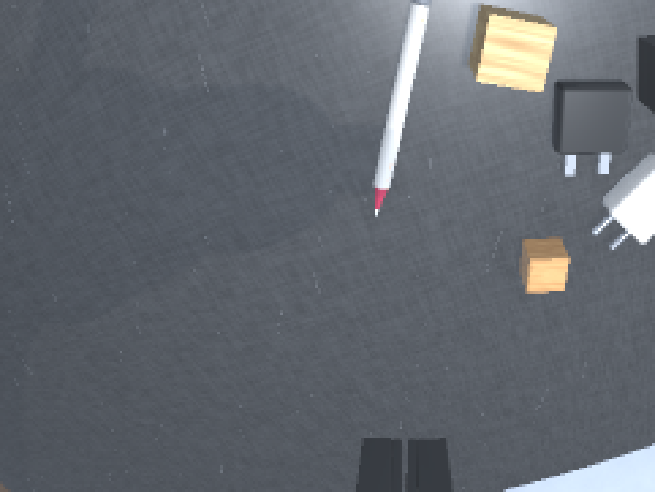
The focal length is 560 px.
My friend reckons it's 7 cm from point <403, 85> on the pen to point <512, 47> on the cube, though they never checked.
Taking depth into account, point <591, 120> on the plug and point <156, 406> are 43.2 cm apart.
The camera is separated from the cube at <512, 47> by 25 cm.
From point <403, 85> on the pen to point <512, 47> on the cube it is 6.6 cm.
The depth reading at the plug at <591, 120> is 28.2 cm.
